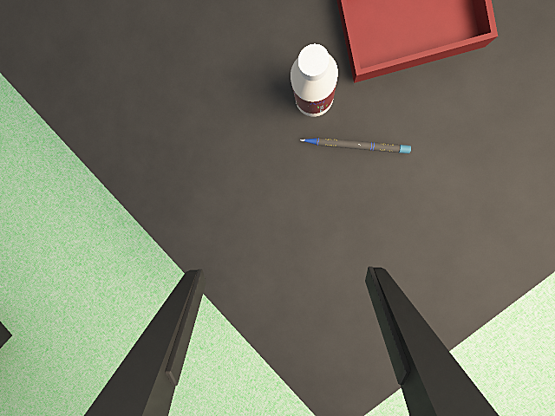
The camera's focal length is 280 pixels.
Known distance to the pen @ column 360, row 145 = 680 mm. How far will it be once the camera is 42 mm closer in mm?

638 mm

